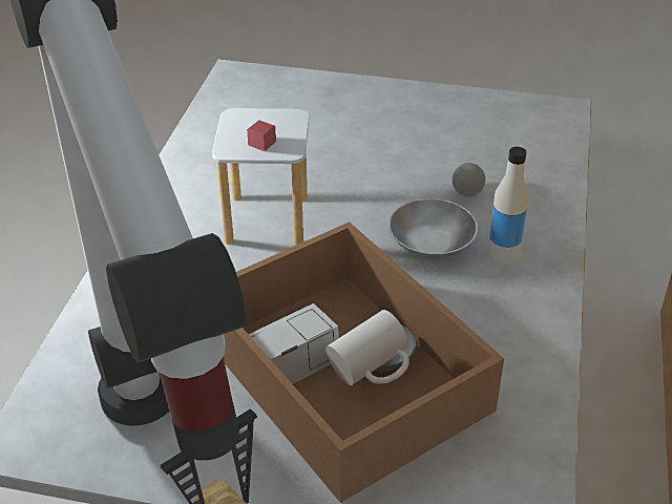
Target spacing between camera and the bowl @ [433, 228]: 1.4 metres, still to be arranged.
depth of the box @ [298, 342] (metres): 1.6
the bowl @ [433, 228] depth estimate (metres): 1.9
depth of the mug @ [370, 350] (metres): 1.5
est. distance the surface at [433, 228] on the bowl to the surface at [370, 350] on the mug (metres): 0.4
